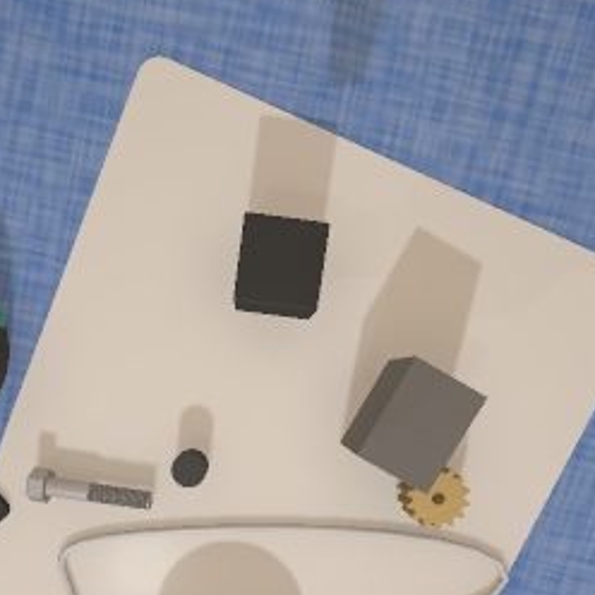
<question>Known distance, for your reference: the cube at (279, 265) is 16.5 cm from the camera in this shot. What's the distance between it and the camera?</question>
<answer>16.5 cm.</answer>
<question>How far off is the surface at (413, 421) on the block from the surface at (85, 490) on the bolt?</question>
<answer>11.3 cm.</answer>
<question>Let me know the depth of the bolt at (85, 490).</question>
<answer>16.3 cm.</answer>
